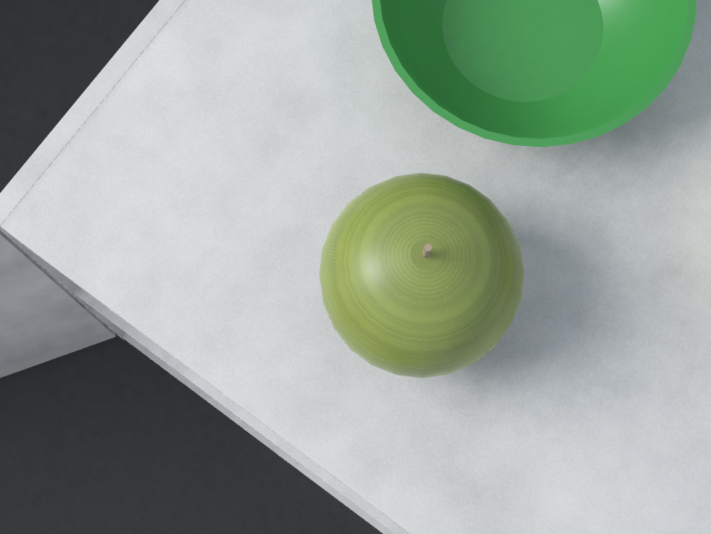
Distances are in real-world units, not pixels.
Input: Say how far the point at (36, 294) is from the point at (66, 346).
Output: I'd say 5 in.
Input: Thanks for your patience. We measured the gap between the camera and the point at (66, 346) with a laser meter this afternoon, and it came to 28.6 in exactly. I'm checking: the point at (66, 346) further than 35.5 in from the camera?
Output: No
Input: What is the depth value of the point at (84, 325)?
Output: That's 27.4 in.
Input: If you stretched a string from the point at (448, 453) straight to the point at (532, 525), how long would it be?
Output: Straight line: 1.5 in.
